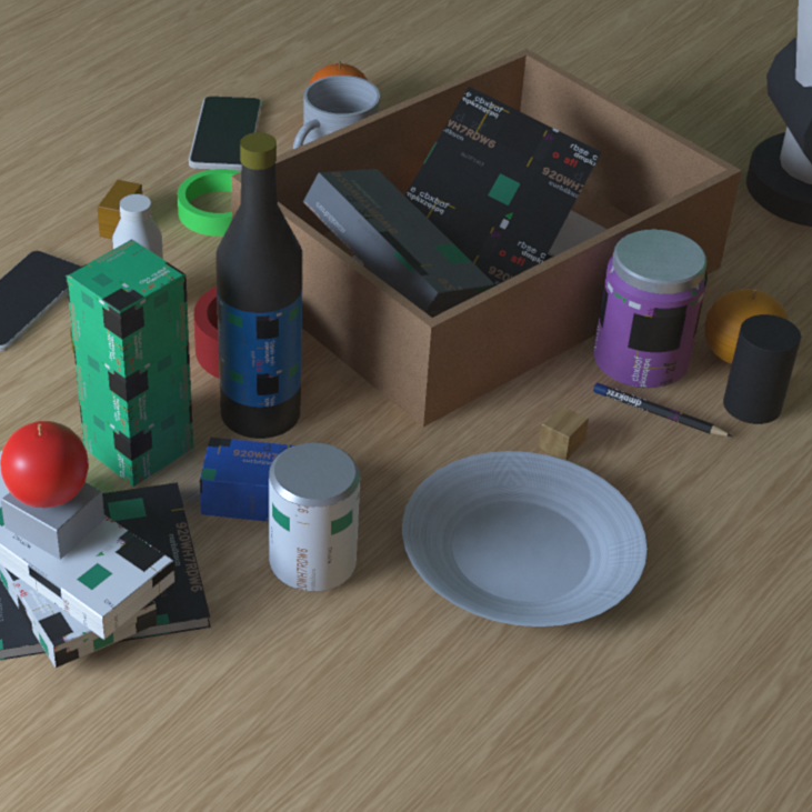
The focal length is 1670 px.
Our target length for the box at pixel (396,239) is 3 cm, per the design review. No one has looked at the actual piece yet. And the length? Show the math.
Distance ≈ 158.3 cm
Endpoints: (325, 172), (459, 304)
Span in the image = √((459 − 325)² + (304 − 172)²) = 188 px
Real span = distance × span in the image ÷ focal length = 158.3 × 188 ÷ 1670 = 17.8 cm
